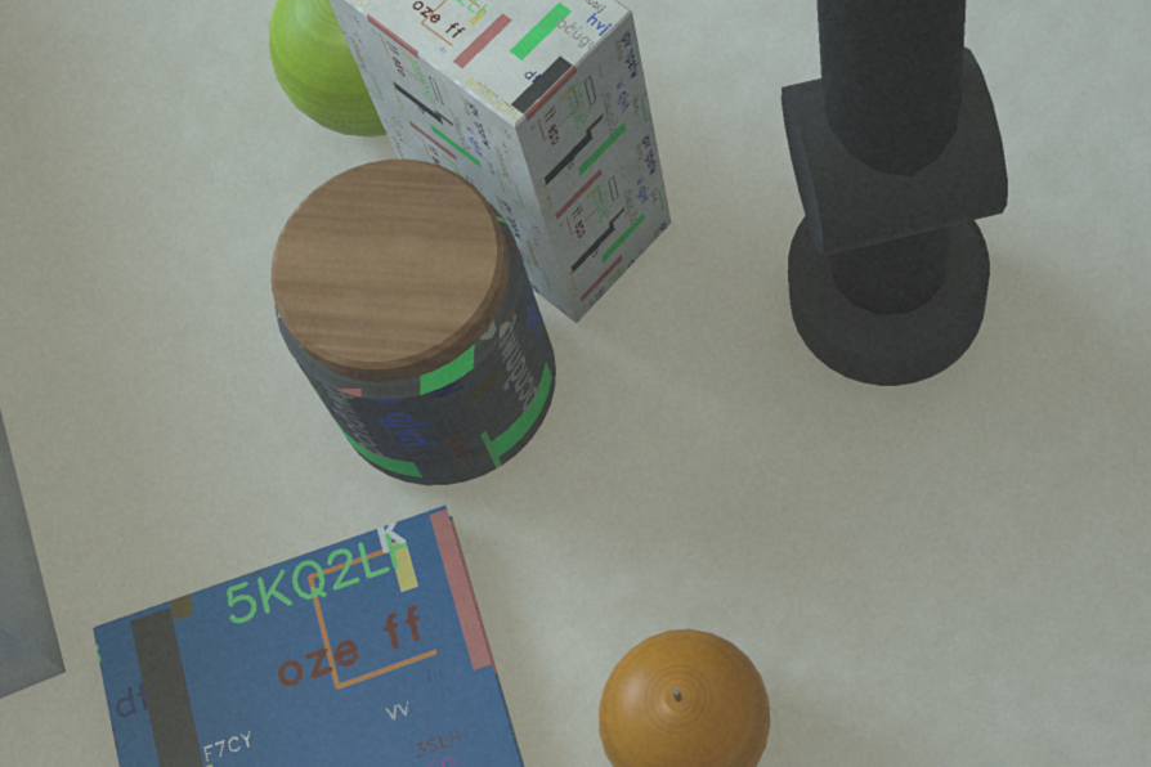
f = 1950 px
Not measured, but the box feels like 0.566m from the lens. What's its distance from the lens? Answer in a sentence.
The camera depth at the box is 0.644m.
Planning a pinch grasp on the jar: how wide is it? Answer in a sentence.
In reality, the jar is 0.083m wide.
